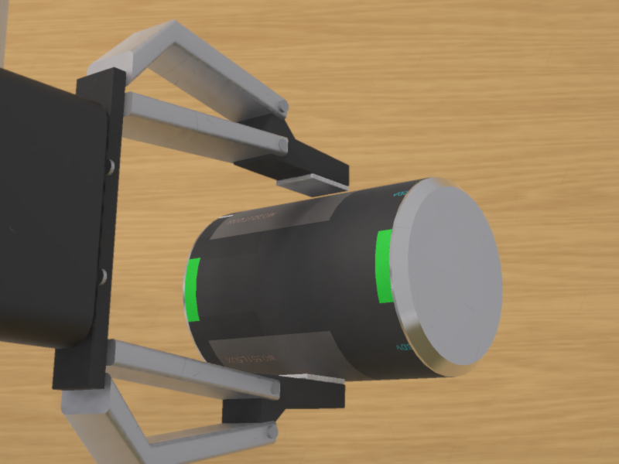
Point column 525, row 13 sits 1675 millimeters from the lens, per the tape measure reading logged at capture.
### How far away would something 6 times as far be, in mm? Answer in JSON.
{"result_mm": 10050}

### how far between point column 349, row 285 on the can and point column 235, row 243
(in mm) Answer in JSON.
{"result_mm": 64}

